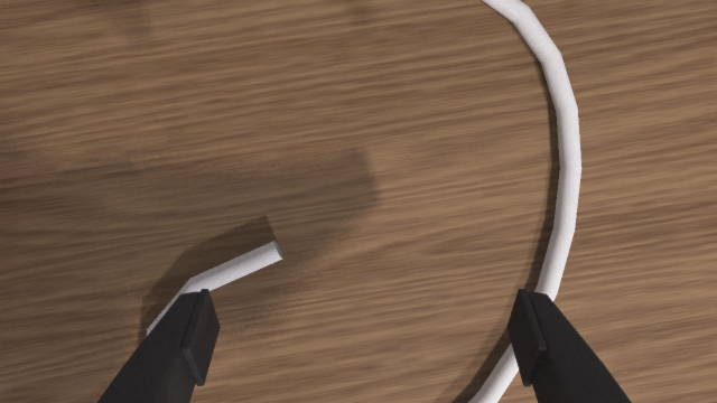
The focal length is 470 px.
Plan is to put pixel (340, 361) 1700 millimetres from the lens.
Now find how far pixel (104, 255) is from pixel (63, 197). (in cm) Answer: 2.4
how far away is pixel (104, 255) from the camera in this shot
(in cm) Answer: 15.9
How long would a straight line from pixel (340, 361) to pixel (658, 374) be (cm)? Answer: 11.3
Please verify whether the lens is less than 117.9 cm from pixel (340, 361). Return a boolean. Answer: True
